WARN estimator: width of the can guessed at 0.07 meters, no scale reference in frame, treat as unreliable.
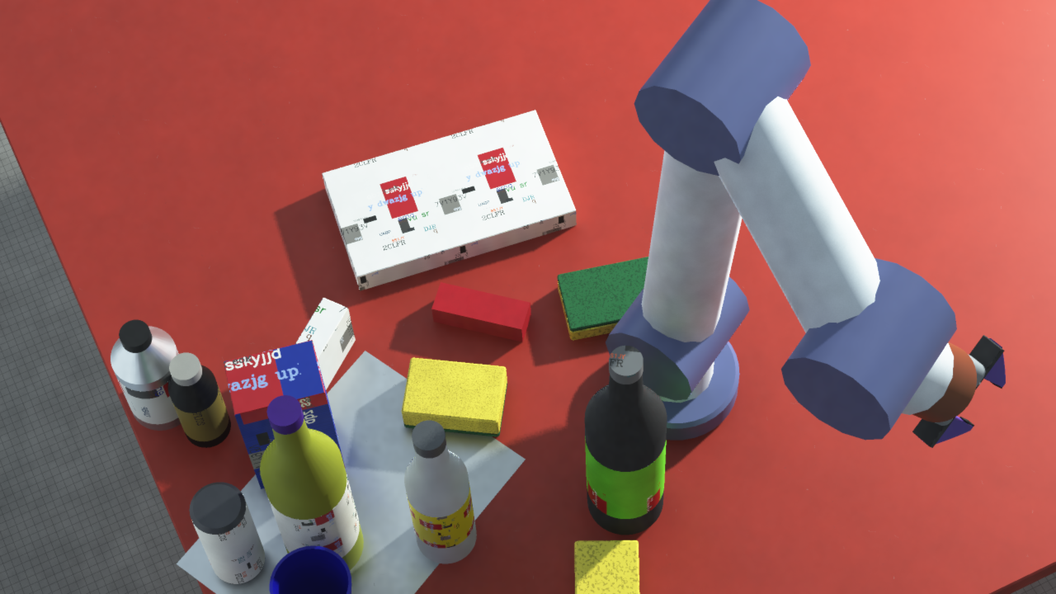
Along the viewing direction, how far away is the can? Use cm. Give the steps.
Physical span ≈ 5.1 cm
Edge pixels: (202, 544), (253, 522)
Span in the image = sqrt((253 - 202)^2 + (544 - 522)^2) = 56 px
Focal length ≈ 2150 px
Distance = focal length * physical span / span in the image = 2150 * 5.1 / 56 = 195.8 cm
